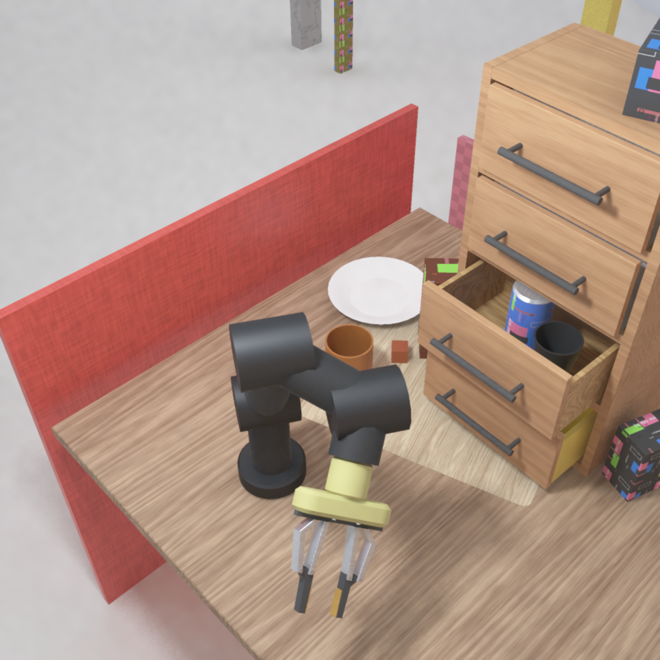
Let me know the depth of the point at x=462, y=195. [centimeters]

193.6 cm

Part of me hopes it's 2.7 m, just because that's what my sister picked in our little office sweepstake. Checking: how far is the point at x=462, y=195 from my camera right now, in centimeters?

193.6 cm

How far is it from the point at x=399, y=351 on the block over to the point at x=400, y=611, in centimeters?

49 cm

